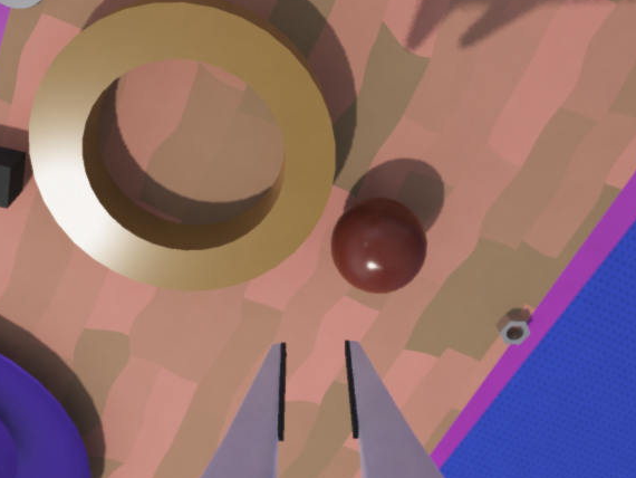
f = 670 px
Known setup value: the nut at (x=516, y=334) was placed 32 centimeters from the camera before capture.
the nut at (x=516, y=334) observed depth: 32 centimeters.
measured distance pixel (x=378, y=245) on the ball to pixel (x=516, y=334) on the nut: 10 centimeters.
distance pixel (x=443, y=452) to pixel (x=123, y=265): 20 centimeters.
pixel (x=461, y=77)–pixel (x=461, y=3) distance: 3 centimeters.
